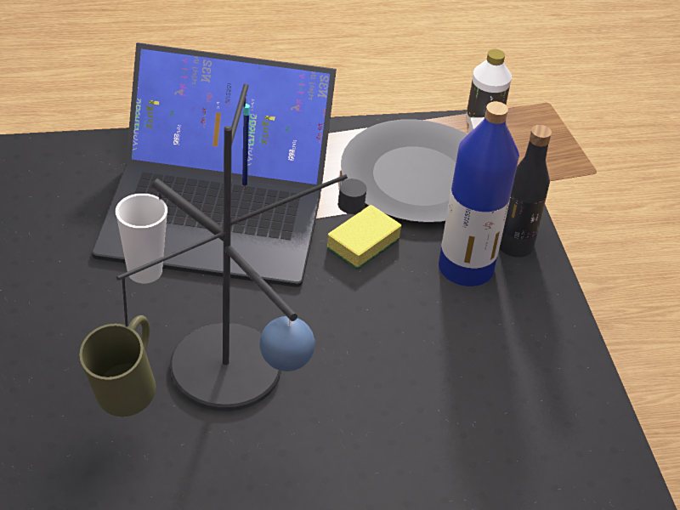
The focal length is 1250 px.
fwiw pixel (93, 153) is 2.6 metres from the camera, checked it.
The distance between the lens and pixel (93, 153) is 2.6 metres.
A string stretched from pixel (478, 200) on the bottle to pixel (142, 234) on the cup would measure 0.6 metres.
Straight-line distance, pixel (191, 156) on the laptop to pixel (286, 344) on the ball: 0.8 metres.
